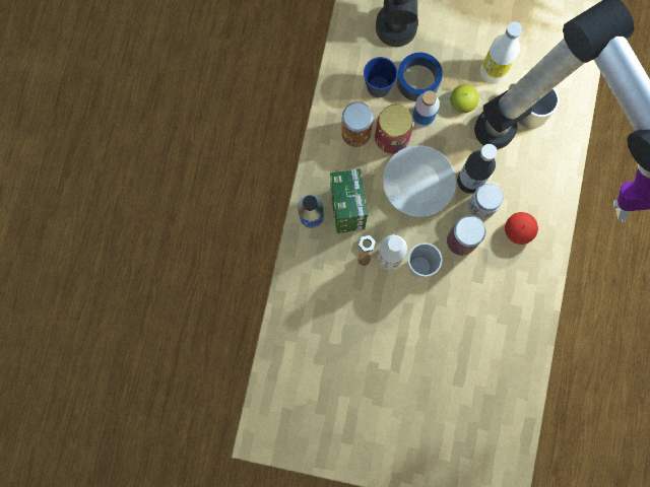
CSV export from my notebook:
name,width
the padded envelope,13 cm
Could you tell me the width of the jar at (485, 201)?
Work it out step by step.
Distance ≈ 177.5 cm
Endpoints: (475, 191), (495, 211)
Size in the image = sqrt((495 - 475)^2 + (211 - 191)^2) = 28 px
Focal length ≈ 840 px
True size = distance * size in the image / focal length = 177.5 * 28 / 840 = 5.9 cm
